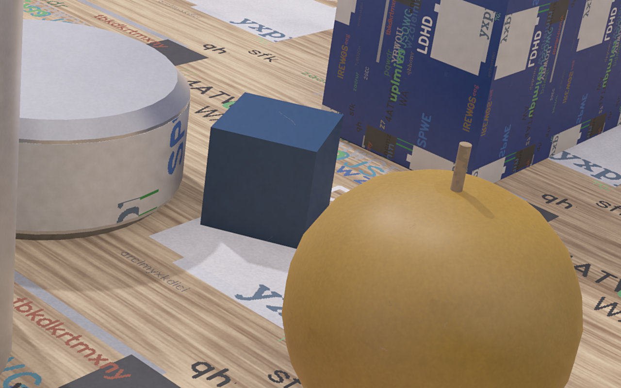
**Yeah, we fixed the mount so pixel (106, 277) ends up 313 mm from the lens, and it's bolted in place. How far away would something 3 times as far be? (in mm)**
939 mm.

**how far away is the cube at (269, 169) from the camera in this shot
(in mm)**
333 mm.

